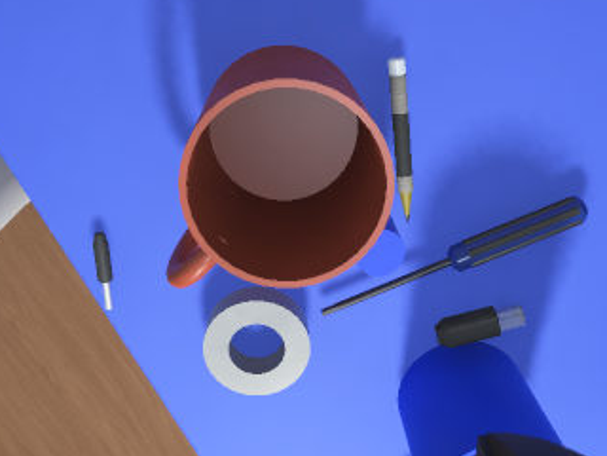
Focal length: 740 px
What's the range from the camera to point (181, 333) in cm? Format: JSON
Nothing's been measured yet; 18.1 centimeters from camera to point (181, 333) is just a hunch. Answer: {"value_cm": 43}
